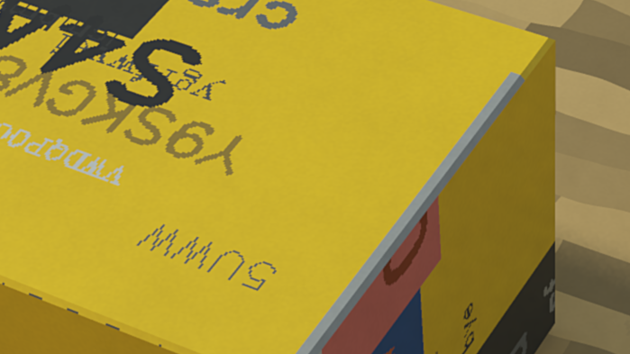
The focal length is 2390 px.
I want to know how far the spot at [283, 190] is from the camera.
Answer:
The spot at [283, 190] sits about 342 mm away.
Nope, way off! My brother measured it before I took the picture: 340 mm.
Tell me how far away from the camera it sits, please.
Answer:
That's 340 mm.
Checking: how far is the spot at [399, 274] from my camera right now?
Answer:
The depth is 335 mm.
